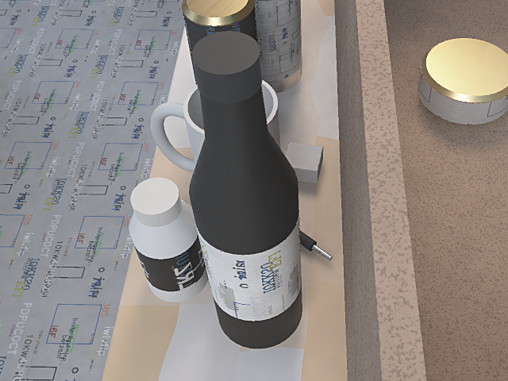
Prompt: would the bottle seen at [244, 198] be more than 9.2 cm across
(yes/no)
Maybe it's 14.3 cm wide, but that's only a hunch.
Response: No.

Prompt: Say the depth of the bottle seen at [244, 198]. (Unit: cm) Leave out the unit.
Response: 33.8

